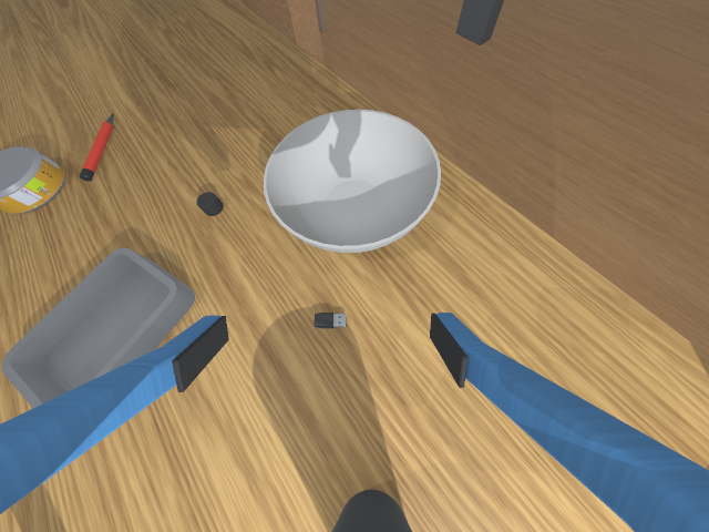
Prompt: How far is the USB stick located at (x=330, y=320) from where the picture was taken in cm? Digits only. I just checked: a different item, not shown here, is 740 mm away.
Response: 23.9

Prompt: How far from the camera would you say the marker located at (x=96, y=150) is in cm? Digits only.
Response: 35.2

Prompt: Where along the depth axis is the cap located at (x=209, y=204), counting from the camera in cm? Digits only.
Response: 29.3

